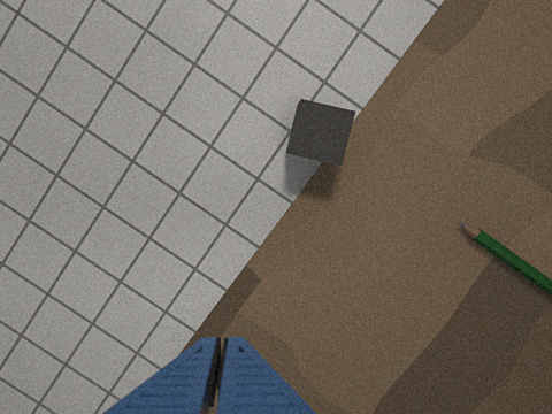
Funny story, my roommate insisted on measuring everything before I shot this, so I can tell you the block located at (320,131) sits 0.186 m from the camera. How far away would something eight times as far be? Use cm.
148.8 cm
